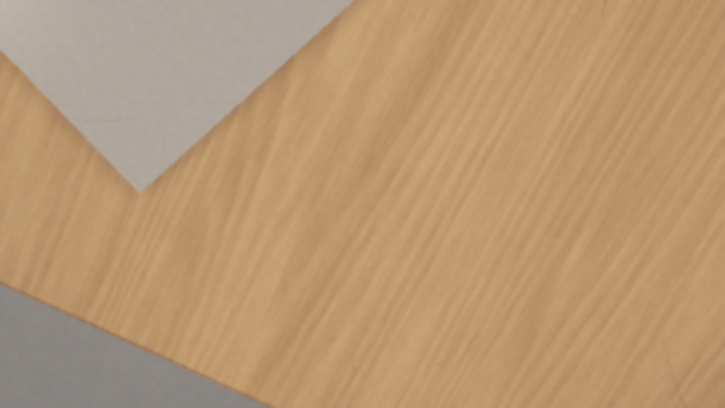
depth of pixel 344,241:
212 mm
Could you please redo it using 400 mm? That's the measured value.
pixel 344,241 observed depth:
400 mm
